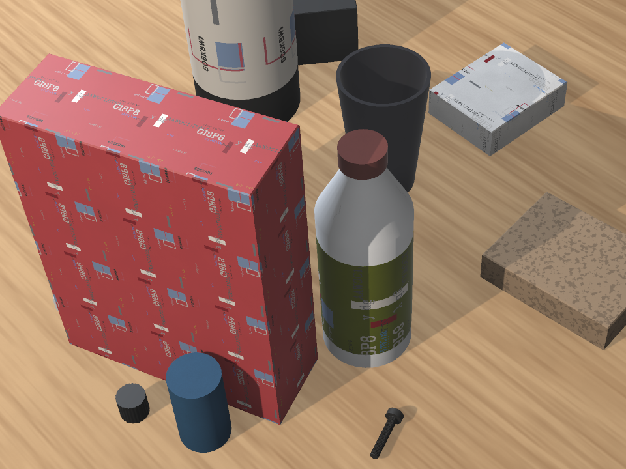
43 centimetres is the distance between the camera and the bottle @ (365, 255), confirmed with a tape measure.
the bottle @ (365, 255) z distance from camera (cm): 43
